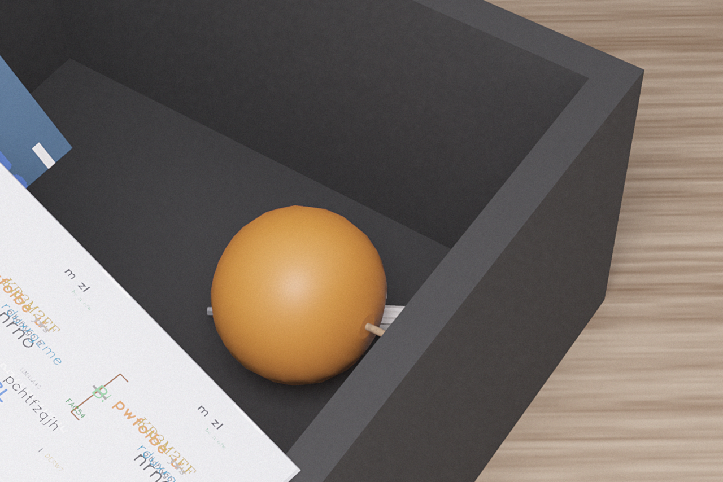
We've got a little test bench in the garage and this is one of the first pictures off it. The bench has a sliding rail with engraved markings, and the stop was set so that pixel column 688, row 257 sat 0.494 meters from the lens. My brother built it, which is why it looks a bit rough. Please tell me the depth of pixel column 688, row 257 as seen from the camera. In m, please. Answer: 0.494 meters
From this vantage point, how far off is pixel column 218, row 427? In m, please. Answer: 0.334 meters
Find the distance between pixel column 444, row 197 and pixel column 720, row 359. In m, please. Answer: 0.093 meters
